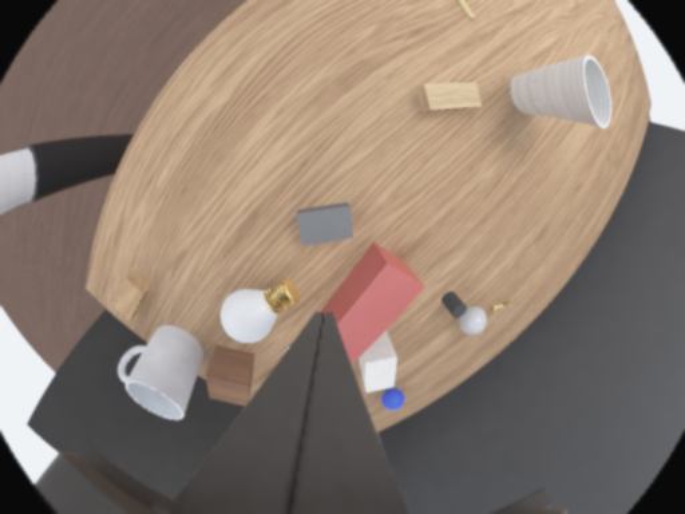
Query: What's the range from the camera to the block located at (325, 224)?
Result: 20.8 cm.
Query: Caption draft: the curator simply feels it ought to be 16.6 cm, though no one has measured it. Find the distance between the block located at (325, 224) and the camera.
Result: 20.8 cm.
